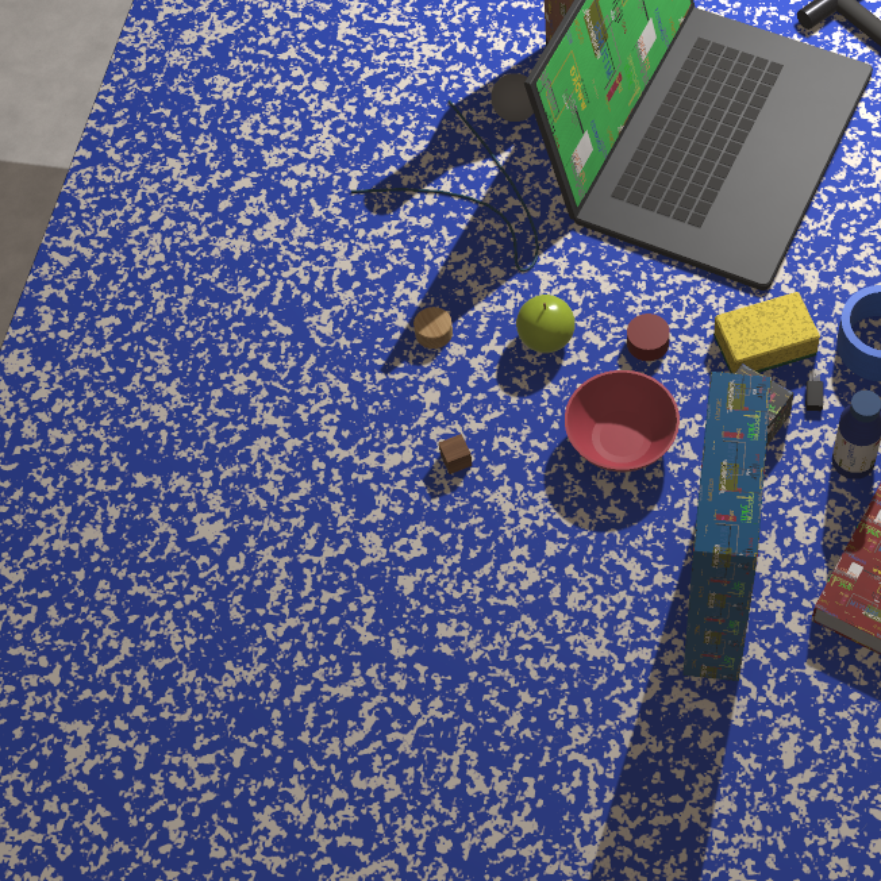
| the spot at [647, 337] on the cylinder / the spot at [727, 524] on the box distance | 0.4 m |
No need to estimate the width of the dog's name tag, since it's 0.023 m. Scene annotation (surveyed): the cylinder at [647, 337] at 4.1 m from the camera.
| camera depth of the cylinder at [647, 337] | 4.1 m |
